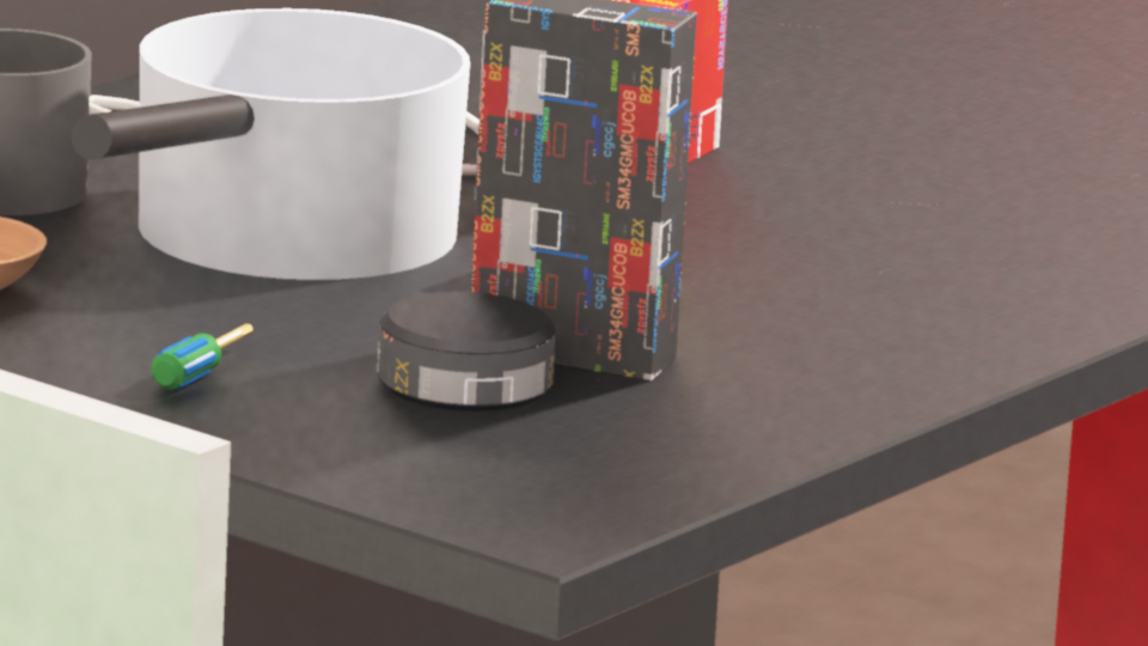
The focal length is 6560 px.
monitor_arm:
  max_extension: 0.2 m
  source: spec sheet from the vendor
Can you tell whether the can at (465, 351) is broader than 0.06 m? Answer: yes
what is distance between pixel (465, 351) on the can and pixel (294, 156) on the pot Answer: 0.22 m
